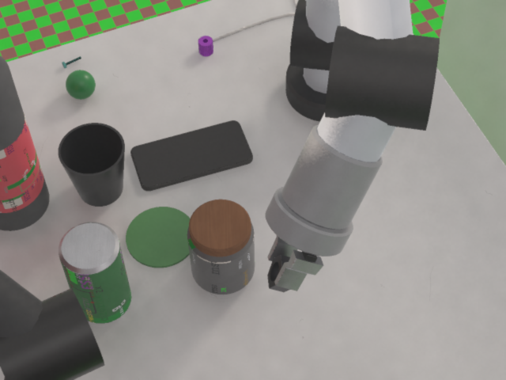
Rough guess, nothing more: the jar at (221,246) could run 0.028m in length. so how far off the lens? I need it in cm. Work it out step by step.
True size ≈ 11.4 cm
Opposite edges: (220, 199), (220, 294)
Apparent size = 294 − 199 = 95 px
Focal length ≈ 990 px
Depth = focal length × true size / apparent size = 990 × 11.4 / 95 = 118.8 cm
